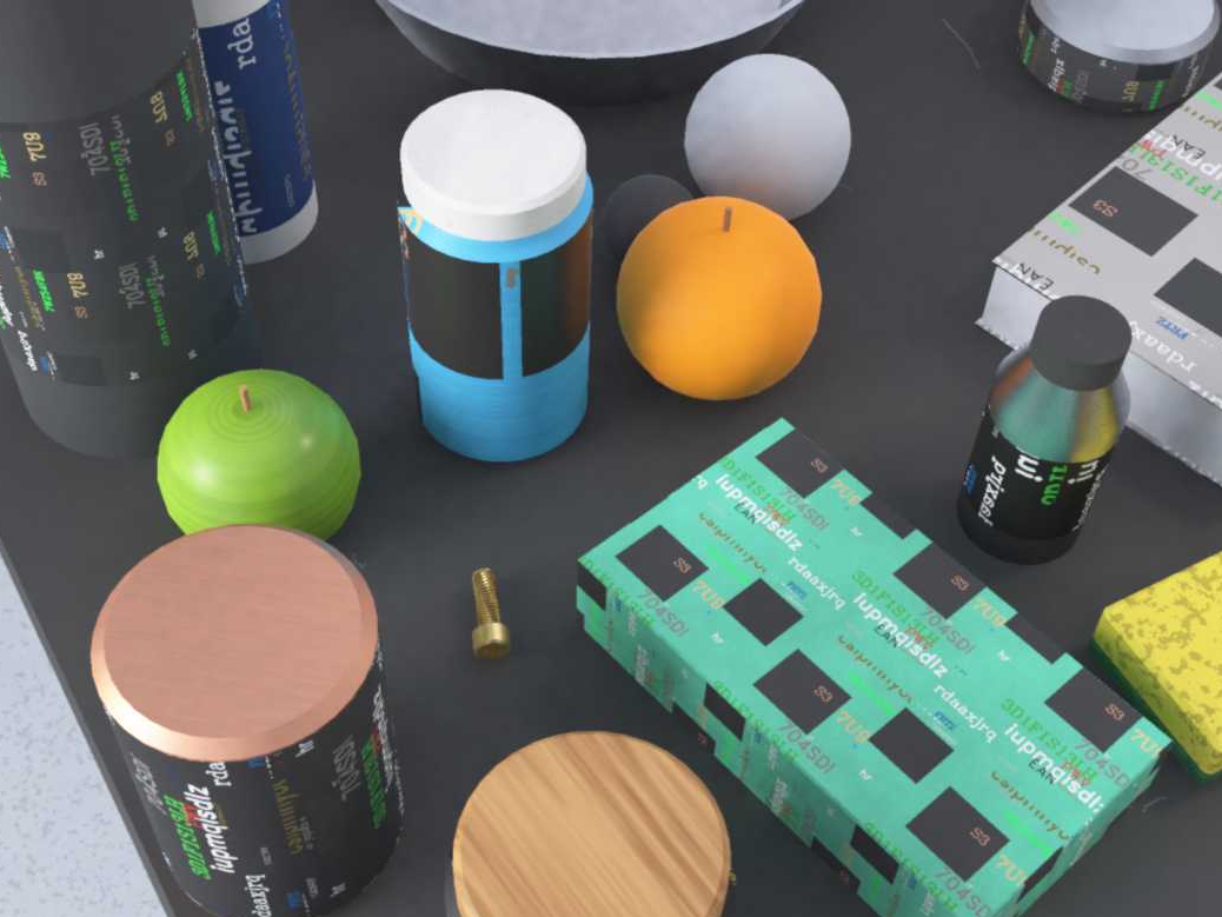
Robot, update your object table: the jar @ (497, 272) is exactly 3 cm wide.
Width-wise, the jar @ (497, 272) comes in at 3 cm.
